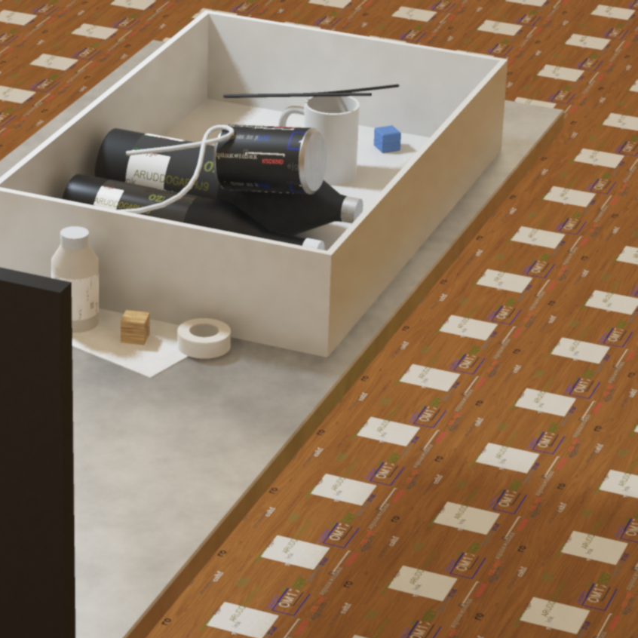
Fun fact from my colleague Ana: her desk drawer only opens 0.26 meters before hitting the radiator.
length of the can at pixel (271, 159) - 0.13 meters
